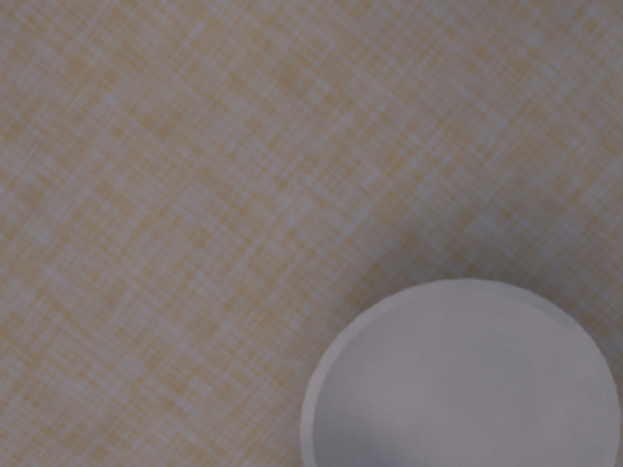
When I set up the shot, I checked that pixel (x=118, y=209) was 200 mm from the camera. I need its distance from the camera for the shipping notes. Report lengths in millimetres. 200 mm
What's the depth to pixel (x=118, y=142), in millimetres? 197 mm
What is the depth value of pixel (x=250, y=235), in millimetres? 199 mm
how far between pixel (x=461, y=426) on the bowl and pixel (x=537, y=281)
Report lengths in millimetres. 48 mm
